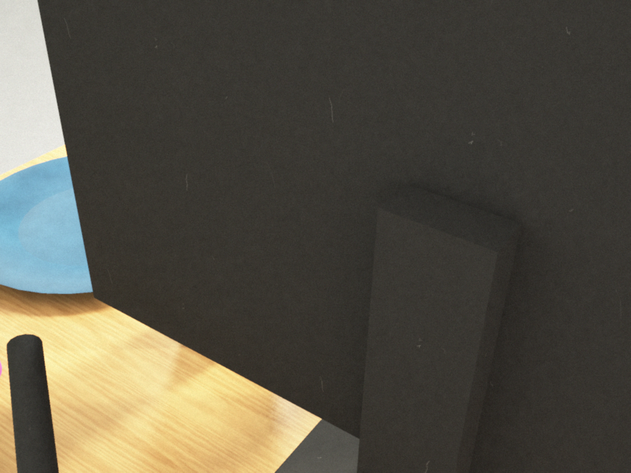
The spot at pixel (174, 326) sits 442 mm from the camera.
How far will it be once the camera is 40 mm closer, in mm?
402
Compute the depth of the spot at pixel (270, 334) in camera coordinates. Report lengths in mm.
393
